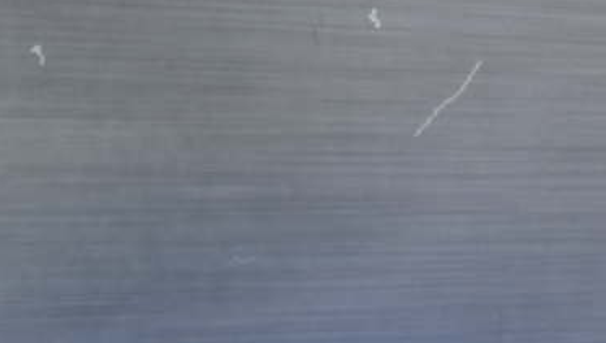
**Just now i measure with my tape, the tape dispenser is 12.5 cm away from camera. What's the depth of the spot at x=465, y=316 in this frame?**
~16.3 cm

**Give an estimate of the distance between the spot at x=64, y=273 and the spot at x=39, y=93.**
~3.1 cm

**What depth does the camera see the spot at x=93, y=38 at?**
~12.5 cm

